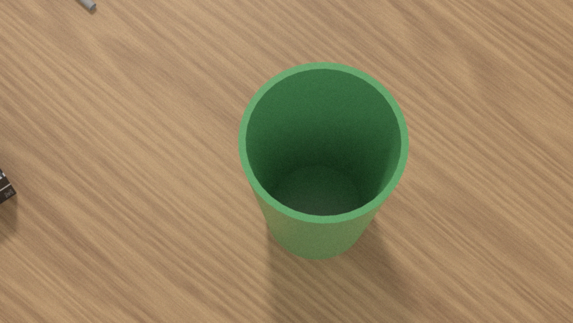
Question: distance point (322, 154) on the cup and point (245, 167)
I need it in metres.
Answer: 0.094 meters

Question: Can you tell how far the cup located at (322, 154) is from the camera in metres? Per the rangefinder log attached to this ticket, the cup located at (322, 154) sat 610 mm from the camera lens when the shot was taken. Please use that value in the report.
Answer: 0.61 meters

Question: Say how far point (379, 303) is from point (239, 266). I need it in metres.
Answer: 0.069 meters

